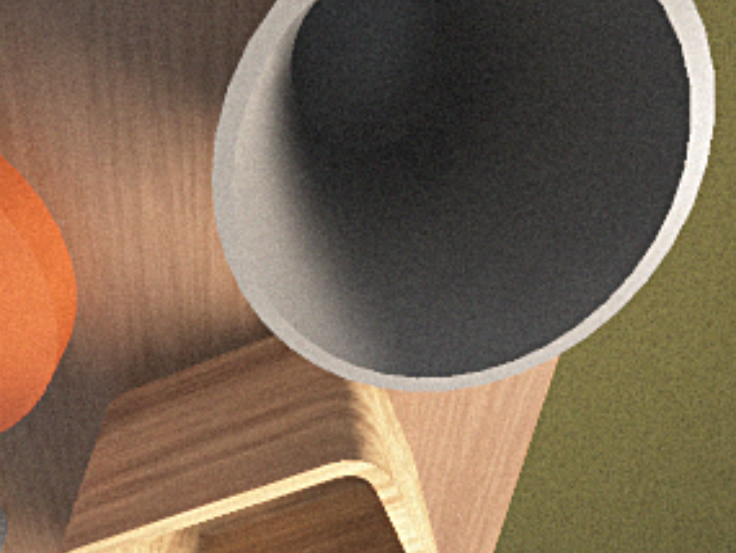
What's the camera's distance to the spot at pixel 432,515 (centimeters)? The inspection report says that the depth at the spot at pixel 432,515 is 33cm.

33

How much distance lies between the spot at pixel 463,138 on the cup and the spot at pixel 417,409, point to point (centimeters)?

13.3

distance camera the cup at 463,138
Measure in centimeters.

21.2

